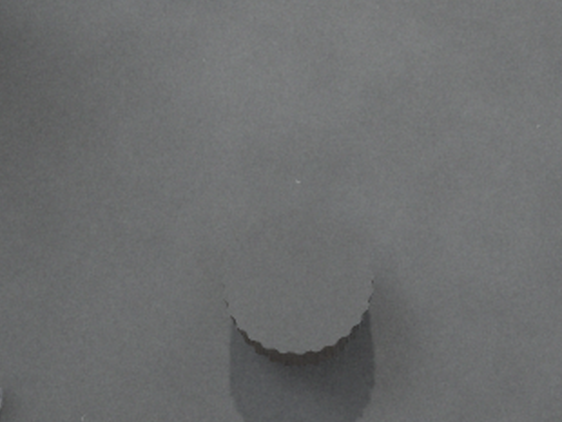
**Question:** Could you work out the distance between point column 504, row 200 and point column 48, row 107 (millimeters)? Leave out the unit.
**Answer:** 198

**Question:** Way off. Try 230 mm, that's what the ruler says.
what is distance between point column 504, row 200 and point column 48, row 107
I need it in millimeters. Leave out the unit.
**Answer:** 230

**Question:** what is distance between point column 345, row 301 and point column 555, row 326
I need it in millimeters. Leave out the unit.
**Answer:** 106

